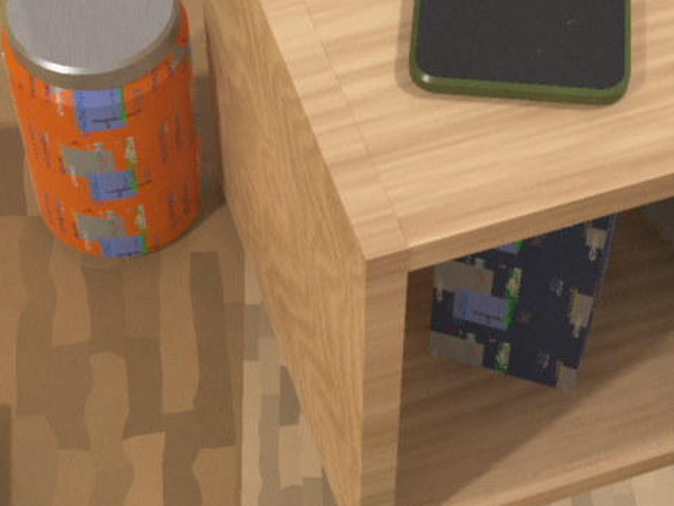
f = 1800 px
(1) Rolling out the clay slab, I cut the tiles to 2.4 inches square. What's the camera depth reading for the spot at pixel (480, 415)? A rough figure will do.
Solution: About 32 inches
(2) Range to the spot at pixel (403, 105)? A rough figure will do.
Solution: About 24 inches
